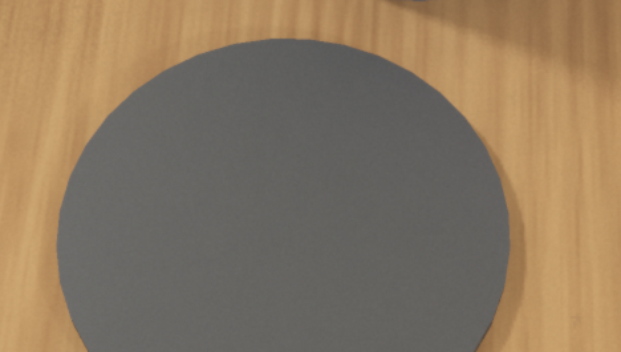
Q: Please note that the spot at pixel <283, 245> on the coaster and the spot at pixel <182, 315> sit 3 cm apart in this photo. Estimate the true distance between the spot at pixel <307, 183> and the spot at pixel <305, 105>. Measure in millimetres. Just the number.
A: 22
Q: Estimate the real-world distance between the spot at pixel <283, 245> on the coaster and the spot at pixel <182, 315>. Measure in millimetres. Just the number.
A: 30
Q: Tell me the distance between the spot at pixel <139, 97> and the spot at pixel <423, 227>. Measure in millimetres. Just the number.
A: 80
